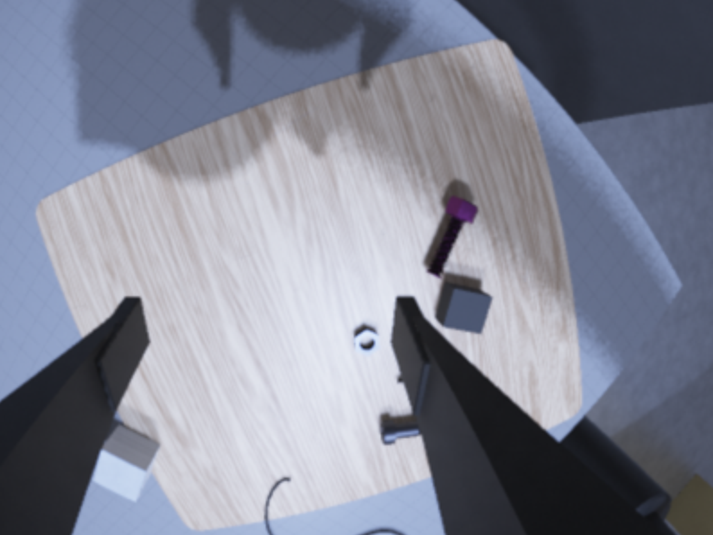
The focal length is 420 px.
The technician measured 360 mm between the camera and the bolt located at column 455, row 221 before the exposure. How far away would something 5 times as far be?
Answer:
1800 mm
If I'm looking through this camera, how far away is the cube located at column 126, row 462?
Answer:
338 mm
